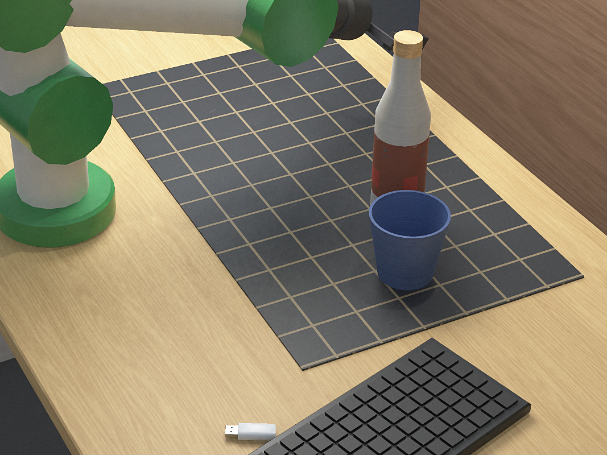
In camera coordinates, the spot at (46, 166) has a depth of 1.53 meters.
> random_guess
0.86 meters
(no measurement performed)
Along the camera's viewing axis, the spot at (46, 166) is 1.53 meters out.
